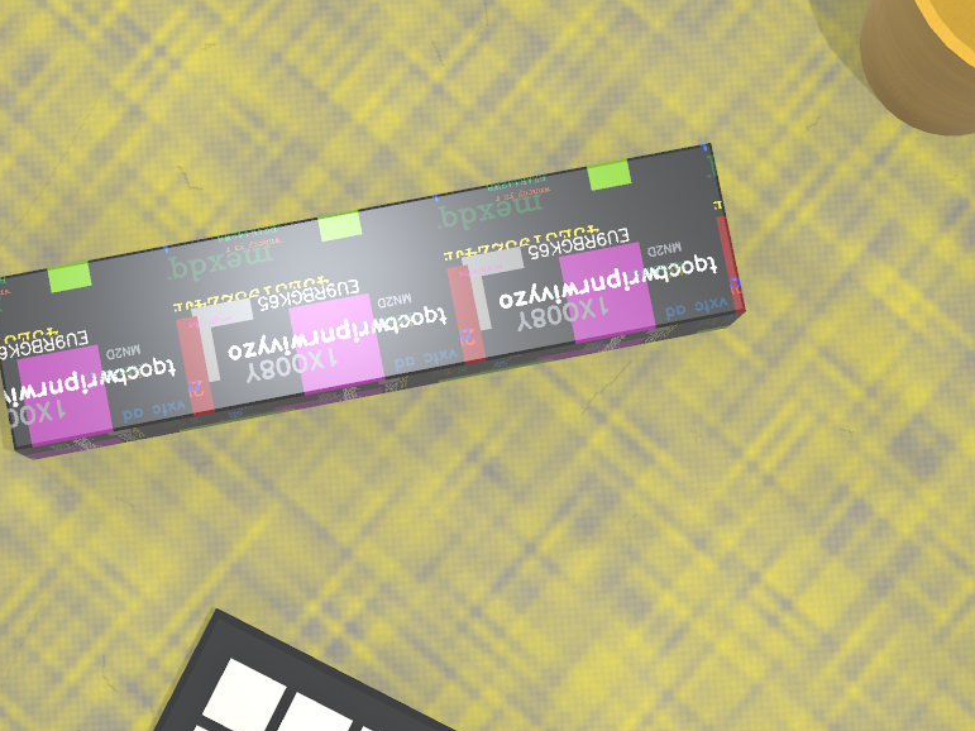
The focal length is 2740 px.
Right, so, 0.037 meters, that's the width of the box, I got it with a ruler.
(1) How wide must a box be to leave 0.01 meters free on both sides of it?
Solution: That would be 0.057 meters.
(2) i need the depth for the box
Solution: 0.547 meters.
